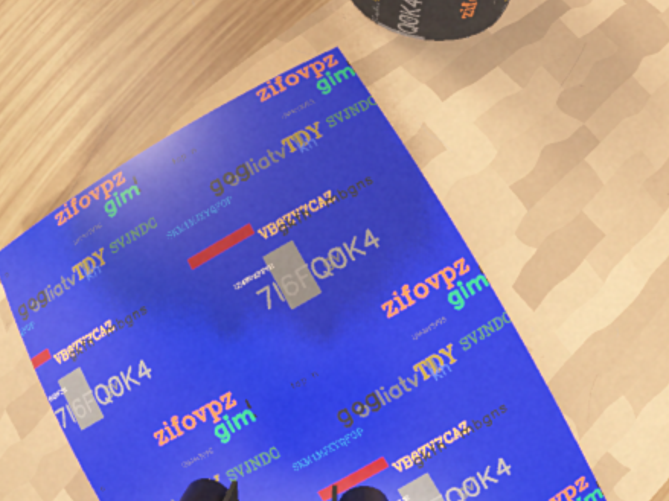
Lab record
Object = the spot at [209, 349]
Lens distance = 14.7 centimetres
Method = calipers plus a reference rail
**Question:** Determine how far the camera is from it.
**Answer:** 14.7 centimetres

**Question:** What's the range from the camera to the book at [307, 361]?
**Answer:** 14.5 centimetres

